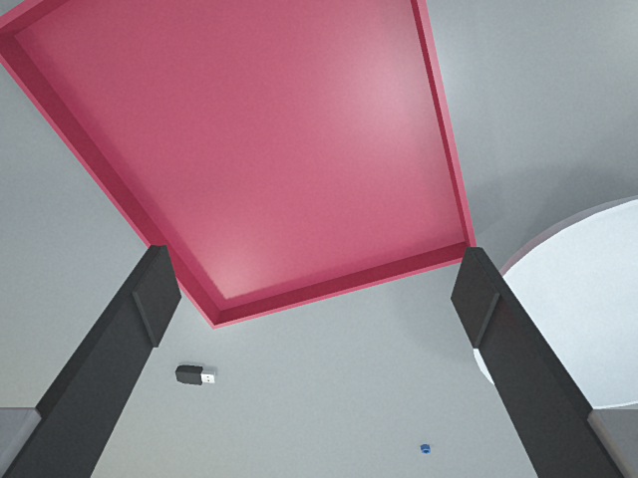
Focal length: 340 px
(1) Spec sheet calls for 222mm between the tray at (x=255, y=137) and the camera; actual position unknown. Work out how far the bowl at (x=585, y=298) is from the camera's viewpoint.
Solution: ~246mm
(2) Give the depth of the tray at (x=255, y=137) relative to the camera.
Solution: ~198mm
